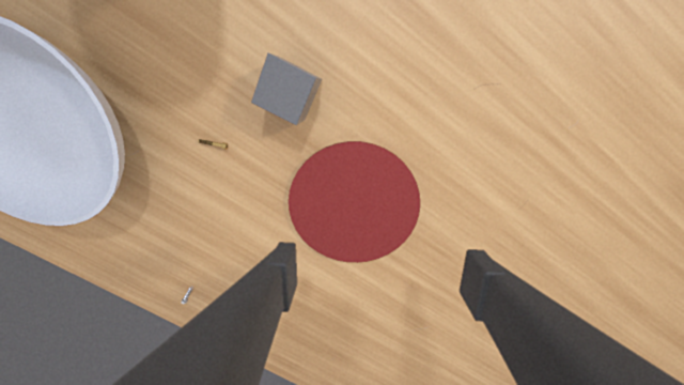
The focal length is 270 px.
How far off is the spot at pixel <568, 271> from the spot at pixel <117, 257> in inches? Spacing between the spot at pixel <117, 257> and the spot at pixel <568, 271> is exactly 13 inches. 13
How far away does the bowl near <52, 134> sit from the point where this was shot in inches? 6.5
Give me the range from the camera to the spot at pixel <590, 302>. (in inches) 7.7
